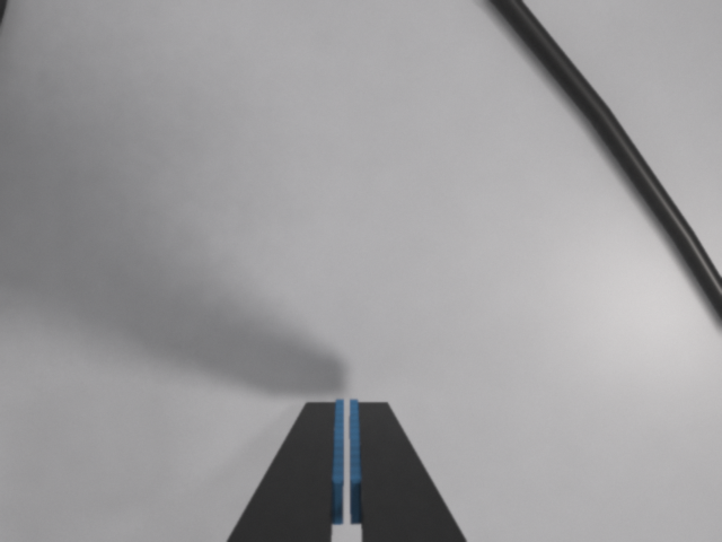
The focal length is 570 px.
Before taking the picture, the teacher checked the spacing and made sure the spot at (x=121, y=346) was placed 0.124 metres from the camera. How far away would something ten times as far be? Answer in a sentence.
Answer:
That comes to 1.24 metres.
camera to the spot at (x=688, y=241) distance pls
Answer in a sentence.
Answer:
The camera is 0.118 metres from the spot at (x=688, y=241).
